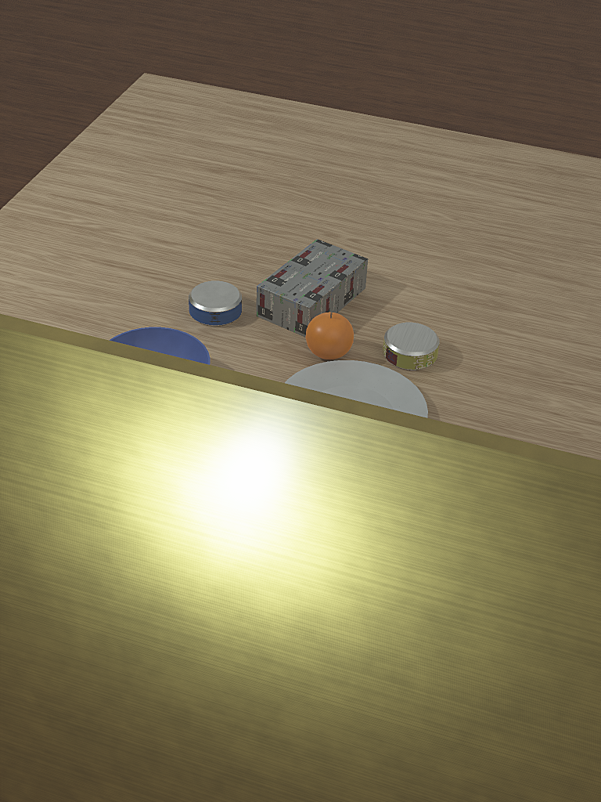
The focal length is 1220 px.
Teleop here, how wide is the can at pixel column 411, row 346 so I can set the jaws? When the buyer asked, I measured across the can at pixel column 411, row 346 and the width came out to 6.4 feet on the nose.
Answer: 6.4 feet can't be right. It looks like about 0.3 feet.
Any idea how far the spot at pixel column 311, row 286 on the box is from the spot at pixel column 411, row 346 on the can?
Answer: 0.6 feet
